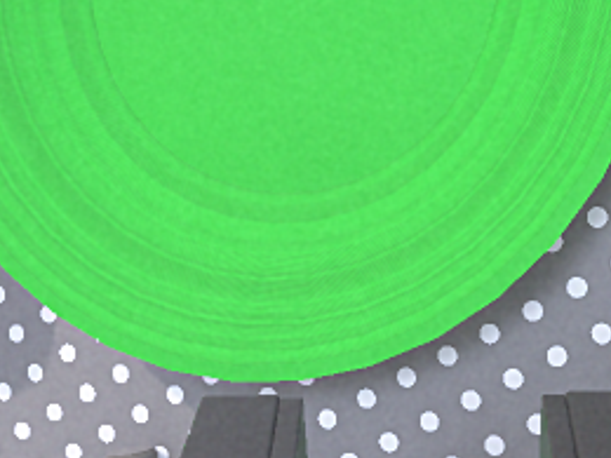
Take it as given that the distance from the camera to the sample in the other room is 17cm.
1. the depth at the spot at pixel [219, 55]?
24.7cm
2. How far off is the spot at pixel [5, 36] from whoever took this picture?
25.7cm
